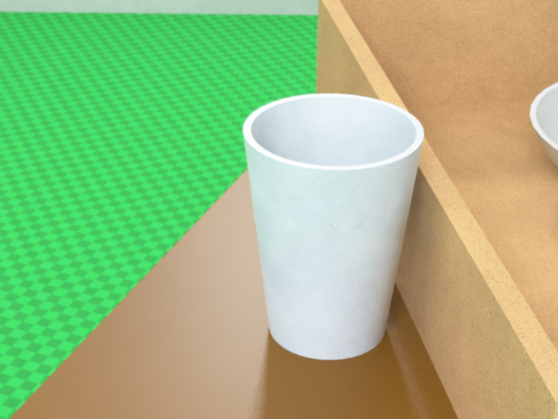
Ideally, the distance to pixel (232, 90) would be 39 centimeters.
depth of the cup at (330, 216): 50 centimeters.
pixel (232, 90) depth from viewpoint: 263 centimeters.
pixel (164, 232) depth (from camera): 210 centimeters.
